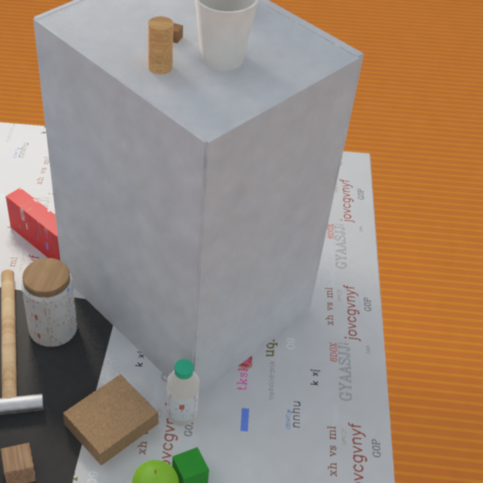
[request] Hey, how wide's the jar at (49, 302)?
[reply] 8.4 cm
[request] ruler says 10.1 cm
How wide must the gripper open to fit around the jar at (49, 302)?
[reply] 10.1 cm
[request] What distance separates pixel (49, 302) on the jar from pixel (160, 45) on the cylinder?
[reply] 61.6 cm
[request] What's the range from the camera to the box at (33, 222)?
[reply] 196.2 cm
